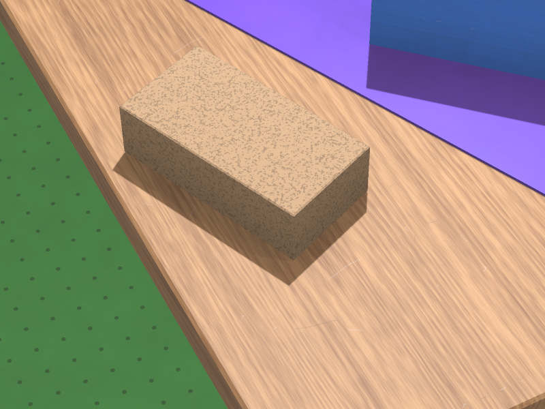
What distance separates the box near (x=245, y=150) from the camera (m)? 0.826 m
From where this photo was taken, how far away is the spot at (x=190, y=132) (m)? 0.835 m
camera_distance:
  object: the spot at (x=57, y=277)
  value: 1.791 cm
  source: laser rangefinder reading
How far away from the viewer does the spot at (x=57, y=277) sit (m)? It looks closer to 1.791 m, so I'd double-check that 1.791 cm.
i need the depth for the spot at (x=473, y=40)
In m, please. 0.904 m
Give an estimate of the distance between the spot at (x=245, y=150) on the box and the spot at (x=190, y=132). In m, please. 0.033 m
